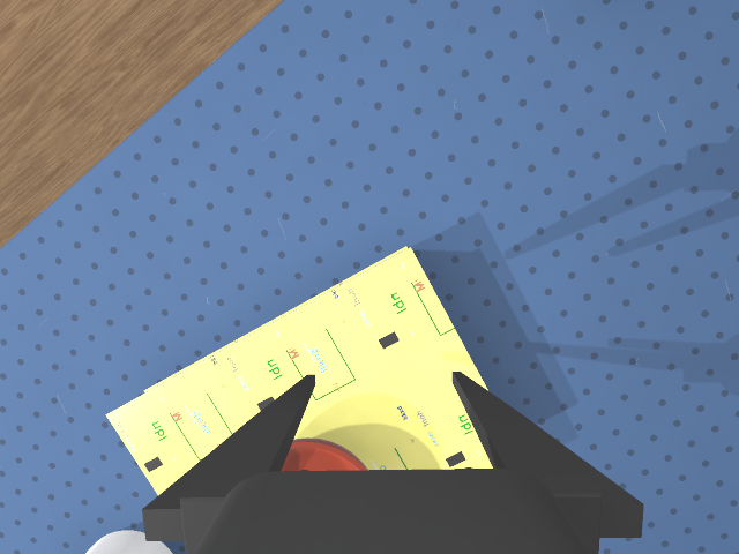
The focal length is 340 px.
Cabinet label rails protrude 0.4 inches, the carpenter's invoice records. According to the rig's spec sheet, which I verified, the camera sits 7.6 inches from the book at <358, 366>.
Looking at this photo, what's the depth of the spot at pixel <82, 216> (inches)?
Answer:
8.8 inches
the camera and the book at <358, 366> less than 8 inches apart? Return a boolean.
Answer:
True
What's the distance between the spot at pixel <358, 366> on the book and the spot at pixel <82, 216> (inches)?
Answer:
8.1 inches
